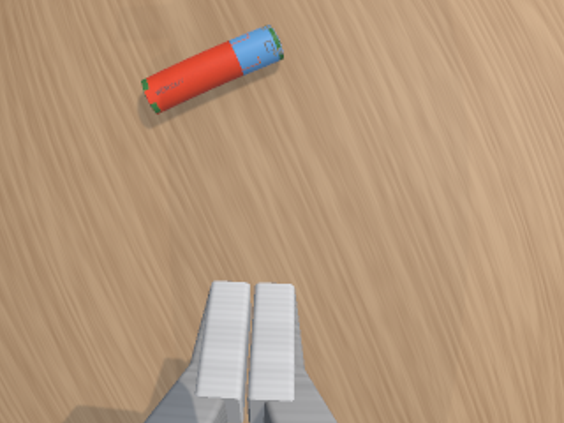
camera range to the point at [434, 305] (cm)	20.6
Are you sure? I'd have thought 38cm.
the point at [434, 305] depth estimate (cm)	20.6
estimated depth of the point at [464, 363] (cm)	20.7
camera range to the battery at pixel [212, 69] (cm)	18.5
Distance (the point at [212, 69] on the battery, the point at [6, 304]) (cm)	16.4
